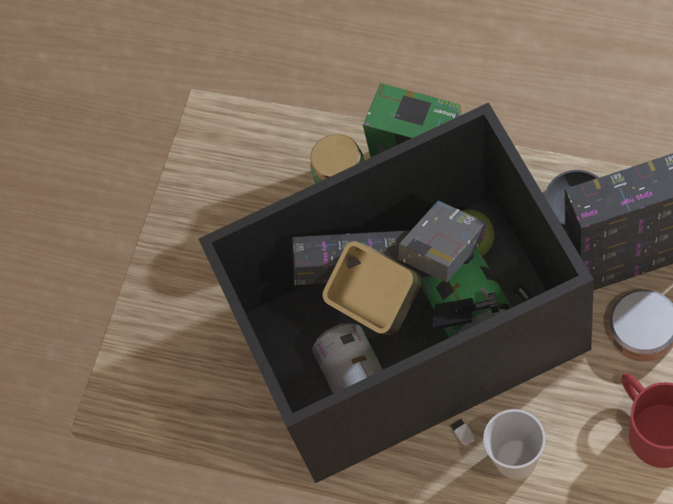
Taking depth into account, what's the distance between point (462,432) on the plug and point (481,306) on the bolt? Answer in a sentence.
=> The segment joining point (462,432) on the plug and point (481,306) on the bolt has a length of 0.18 metres.
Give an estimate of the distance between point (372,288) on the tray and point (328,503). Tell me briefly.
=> Point (372,288) on the tray and point (328,503) are 0.91 metres apart.
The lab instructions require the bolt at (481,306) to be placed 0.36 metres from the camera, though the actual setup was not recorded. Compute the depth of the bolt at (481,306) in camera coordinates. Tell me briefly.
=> The depth at the bolt at (481,306) is 1.85 metres.
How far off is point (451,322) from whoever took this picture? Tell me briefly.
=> Measured from the camera, point (451,322) is 1.85 metres away.
